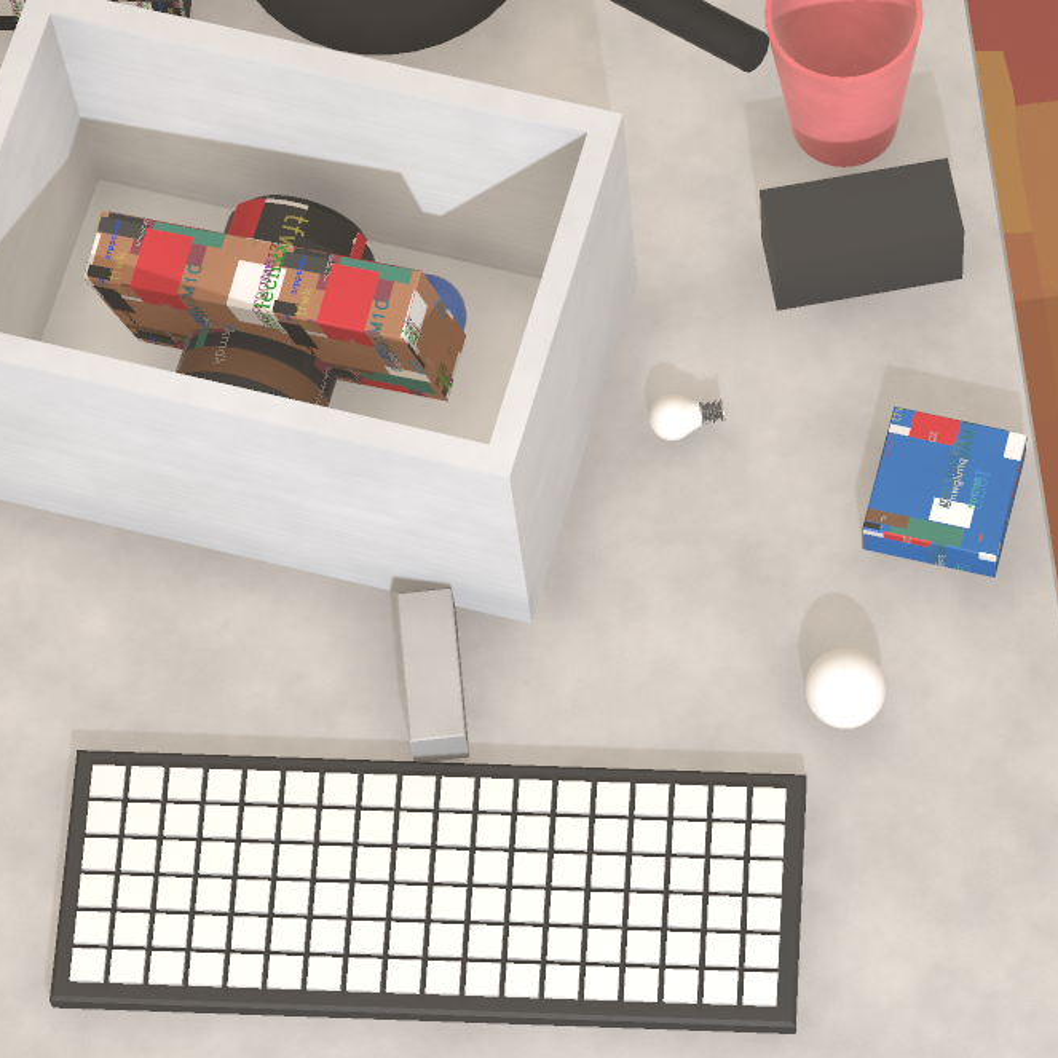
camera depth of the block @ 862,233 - 2.46 m
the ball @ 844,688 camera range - 2.38 m
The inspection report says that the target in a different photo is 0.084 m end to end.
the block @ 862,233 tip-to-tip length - 0.1 m
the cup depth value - 2.55 m
